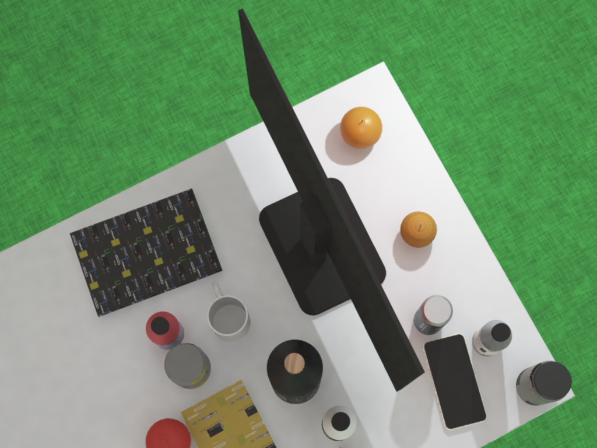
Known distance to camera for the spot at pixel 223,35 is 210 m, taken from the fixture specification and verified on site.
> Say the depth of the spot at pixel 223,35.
I think there's been a mix-up: it looks like 2.68 m, not 210 m.
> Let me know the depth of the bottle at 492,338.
1.75 m
